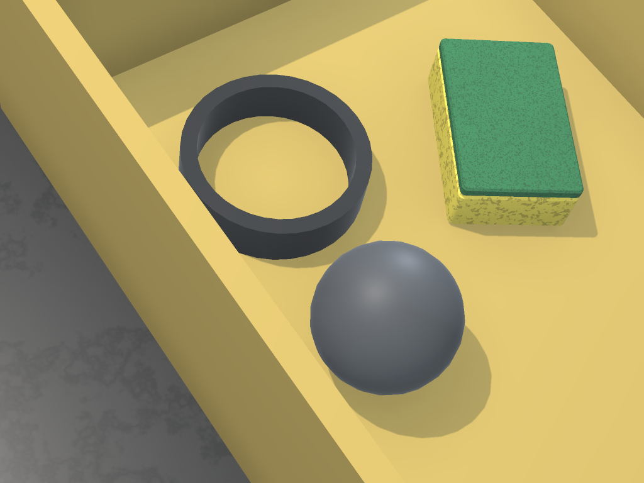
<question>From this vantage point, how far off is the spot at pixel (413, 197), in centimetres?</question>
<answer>57.4 cm.</answer>
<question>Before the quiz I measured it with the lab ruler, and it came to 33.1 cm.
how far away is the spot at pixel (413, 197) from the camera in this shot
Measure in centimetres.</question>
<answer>33.1 cm.</answer>
